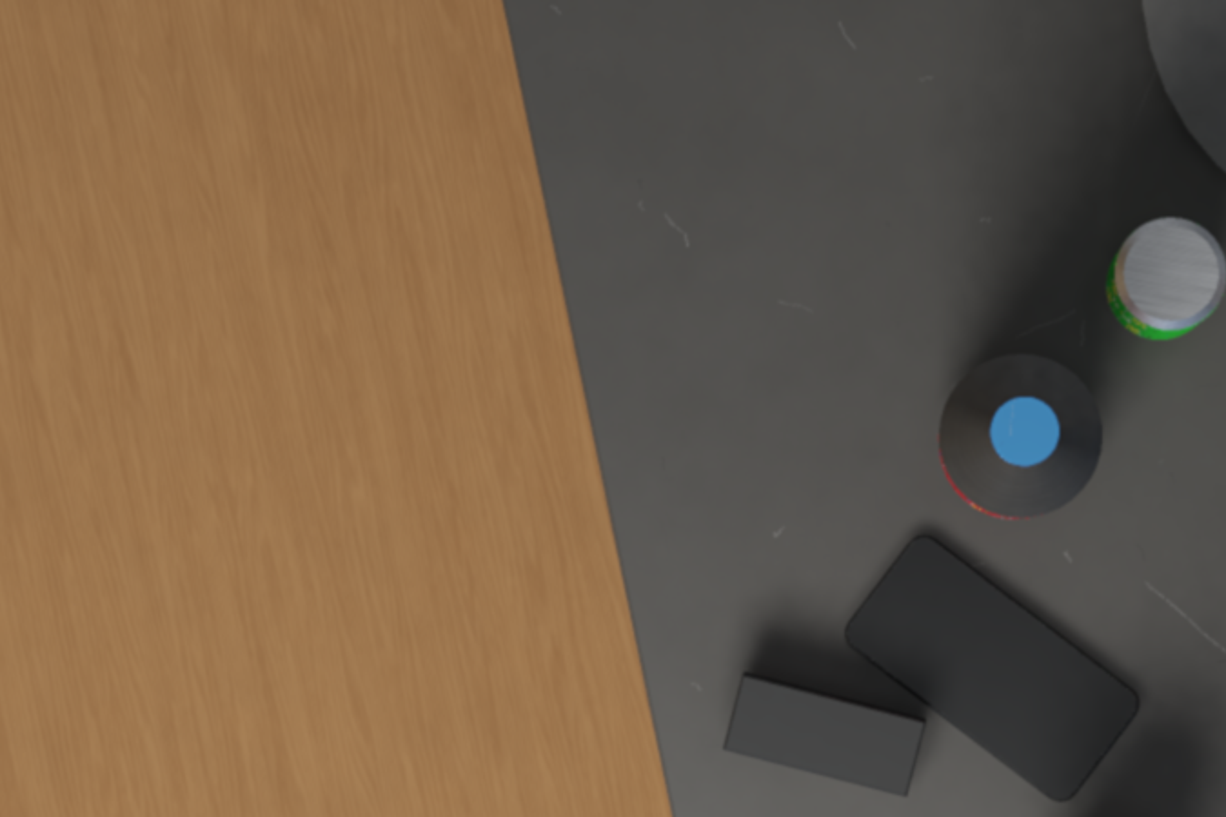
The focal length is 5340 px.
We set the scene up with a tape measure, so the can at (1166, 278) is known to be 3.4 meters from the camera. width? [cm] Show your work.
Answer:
Distance from the camera ≈ 340.0 cm (your figure)
Edges: (1122, 322), (1209, 235)
Span in the image = √((1209 - 1122)² + (322 - 235)²) = 123 px
Physical span = distance from the camera × span in the image / focal length = 340.0 × 123 / 5340 = 7.8 cm
